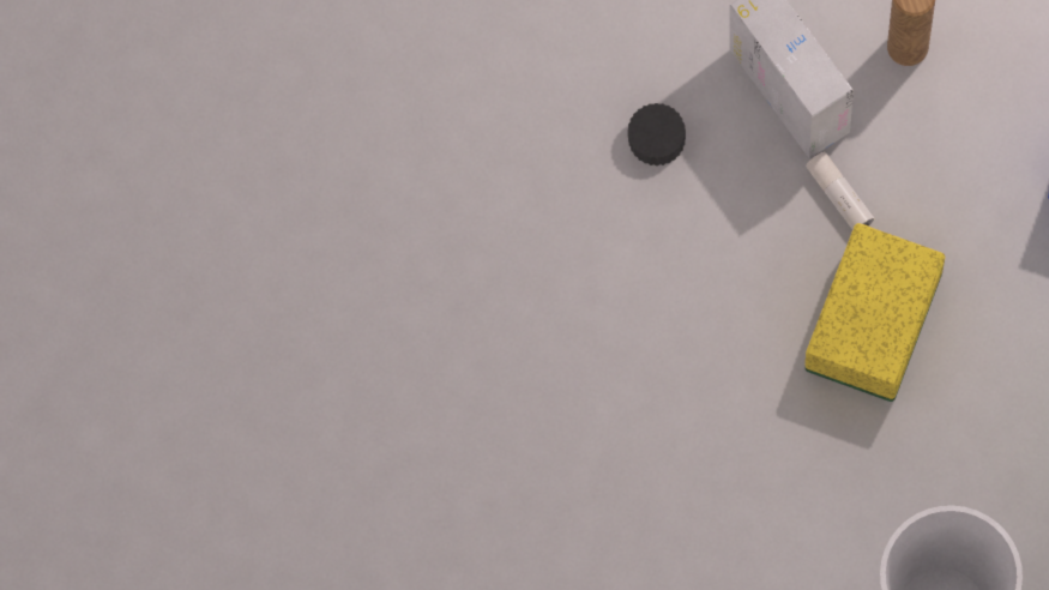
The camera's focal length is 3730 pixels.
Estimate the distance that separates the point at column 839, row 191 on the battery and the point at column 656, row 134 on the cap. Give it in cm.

11

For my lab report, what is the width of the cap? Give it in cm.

3

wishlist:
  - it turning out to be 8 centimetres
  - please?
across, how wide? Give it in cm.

3

